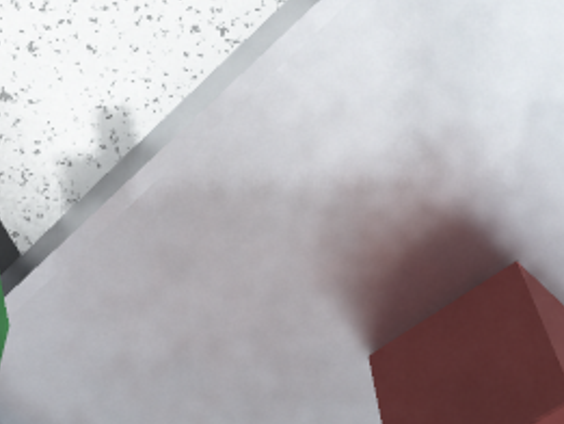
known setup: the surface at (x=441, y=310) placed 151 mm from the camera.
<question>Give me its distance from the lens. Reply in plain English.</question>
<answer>151 mm from the camera.</answer>
